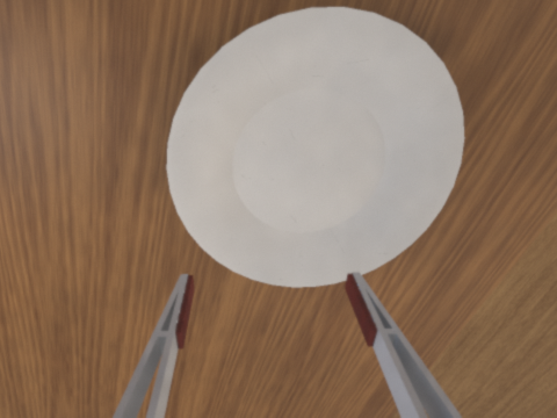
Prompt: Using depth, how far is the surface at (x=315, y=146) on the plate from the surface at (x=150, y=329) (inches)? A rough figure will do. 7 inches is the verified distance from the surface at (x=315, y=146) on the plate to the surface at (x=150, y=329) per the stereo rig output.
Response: 7 inches

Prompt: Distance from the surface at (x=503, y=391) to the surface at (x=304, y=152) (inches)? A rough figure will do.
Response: About 70 inches

